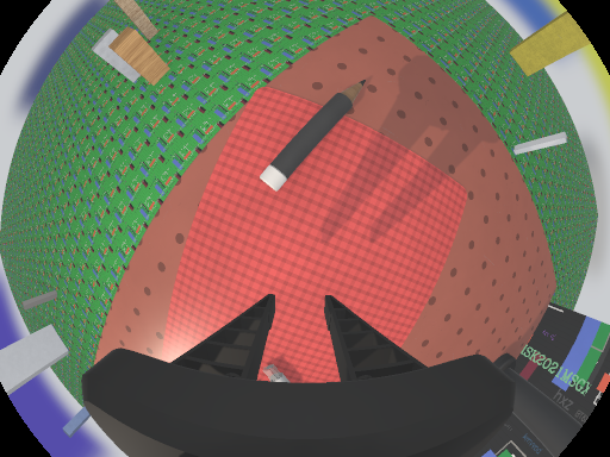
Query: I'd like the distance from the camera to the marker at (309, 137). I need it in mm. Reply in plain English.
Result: The marker at (309, 137) sits 153 millimetres from the camera.
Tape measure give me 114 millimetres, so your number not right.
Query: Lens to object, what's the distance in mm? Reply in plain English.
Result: Relative to the camera, the marker at (309, 137) sits at a depth of 114 millimetres.
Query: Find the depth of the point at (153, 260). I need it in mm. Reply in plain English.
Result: The range from the camera to the point at (153, 260) is 129 millimetres.
